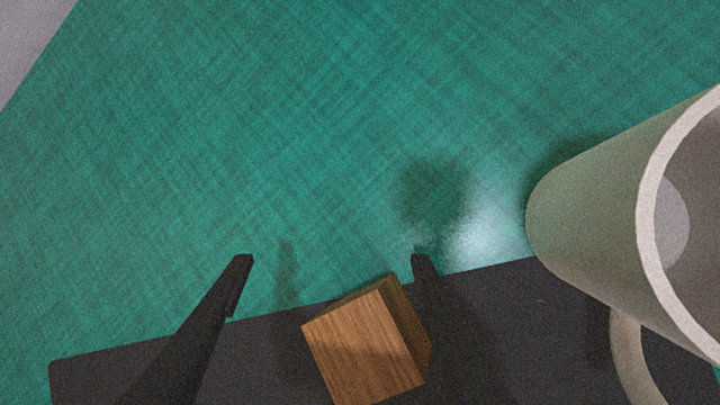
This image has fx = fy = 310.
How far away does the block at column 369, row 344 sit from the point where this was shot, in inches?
5 inches
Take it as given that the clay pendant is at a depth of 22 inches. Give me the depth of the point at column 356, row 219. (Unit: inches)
7 inches
